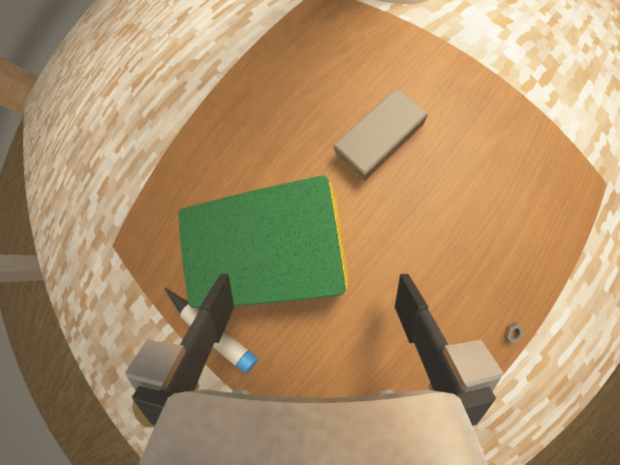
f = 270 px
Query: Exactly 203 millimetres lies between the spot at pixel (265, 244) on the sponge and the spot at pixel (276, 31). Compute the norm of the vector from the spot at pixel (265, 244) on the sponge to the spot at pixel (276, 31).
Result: 203 millimetres.
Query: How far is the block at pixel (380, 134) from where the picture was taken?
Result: 160 millimetres.
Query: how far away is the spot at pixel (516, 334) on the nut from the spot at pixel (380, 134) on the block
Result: 173 millimetres.
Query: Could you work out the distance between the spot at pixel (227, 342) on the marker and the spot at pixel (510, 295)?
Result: 207 millimetres.
